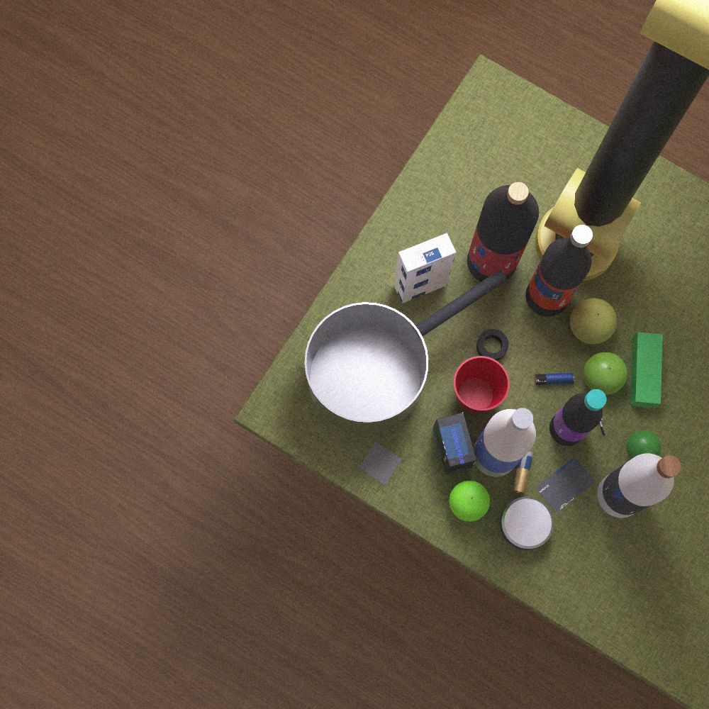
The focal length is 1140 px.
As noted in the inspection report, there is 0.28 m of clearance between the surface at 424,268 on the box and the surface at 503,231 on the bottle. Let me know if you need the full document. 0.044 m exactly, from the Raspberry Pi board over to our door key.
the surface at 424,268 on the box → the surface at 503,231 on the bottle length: 0.28 m
